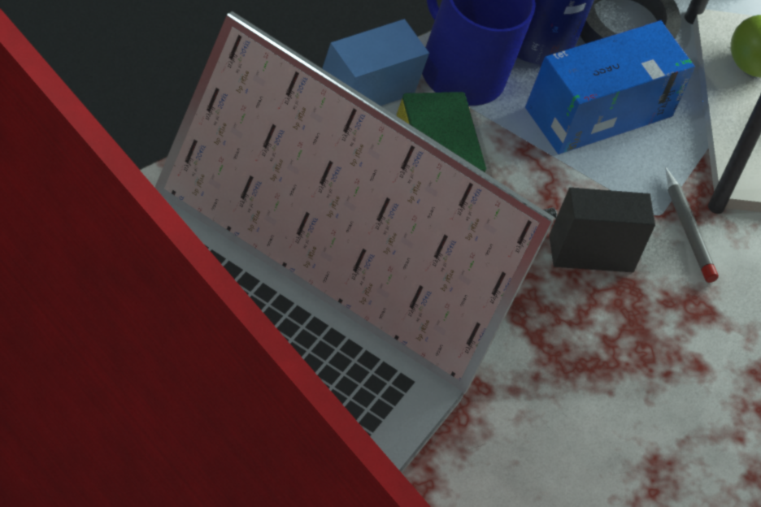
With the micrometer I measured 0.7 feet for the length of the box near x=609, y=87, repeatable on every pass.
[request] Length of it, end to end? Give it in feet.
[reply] According to the information above, 0.7 feet.
